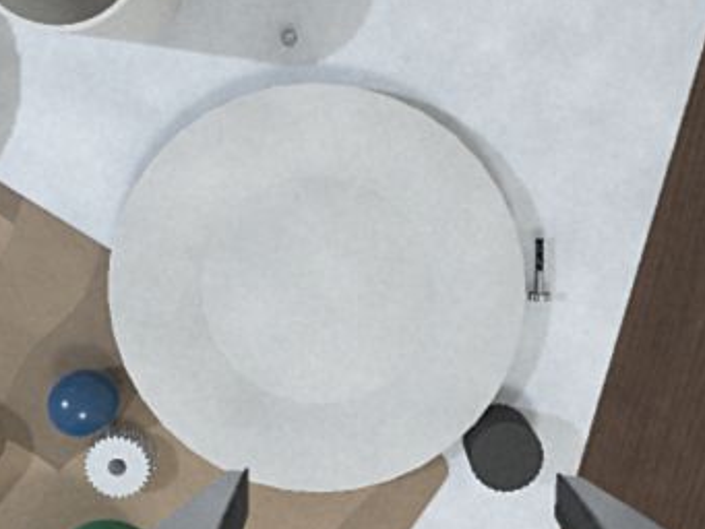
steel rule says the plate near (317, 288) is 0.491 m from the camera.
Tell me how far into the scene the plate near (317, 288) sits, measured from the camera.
According to the information above, 0.491 m.
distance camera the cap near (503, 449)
That's 0.479 m.
